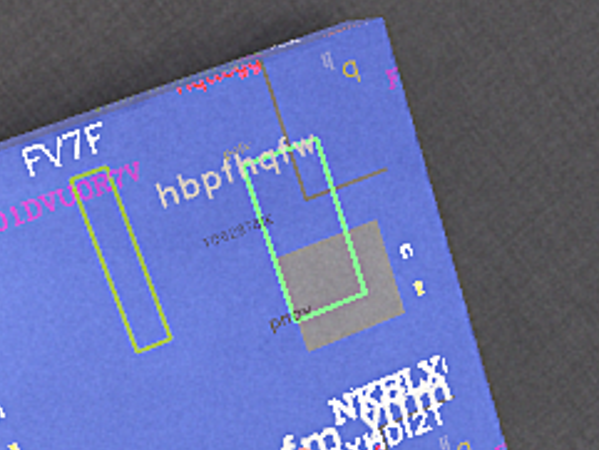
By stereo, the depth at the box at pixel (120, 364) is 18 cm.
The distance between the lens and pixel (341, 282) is 19 cm.
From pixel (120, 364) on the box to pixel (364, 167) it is 7 cm.
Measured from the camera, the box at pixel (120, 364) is 18 cm away.
